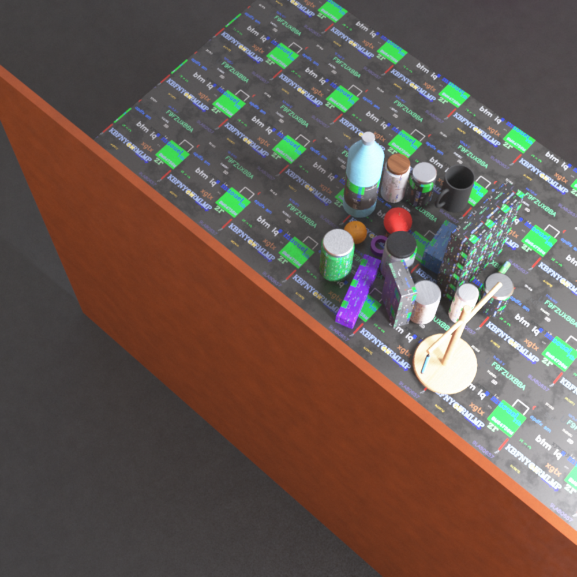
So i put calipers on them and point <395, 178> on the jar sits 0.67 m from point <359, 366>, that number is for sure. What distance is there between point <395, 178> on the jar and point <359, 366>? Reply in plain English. 0.67 m
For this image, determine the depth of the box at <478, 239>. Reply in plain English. The depth is 1.87 m.
